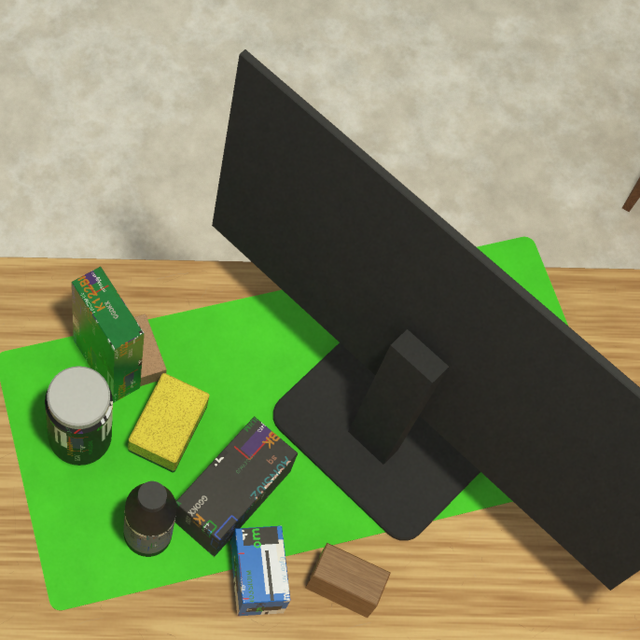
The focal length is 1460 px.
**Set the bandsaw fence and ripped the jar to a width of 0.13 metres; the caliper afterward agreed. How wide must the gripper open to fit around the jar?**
0.13 metres

